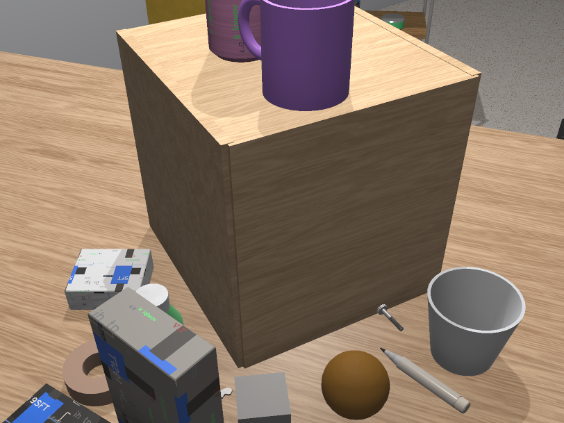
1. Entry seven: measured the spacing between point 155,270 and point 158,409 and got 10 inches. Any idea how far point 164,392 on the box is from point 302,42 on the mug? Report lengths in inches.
9 inches
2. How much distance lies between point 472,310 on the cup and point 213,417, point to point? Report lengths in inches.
10 inches
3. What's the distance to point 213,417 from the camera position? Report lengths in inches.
15 inches from the camera.
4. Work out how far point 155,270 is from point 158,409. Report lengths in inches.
It comes to 10 inches.
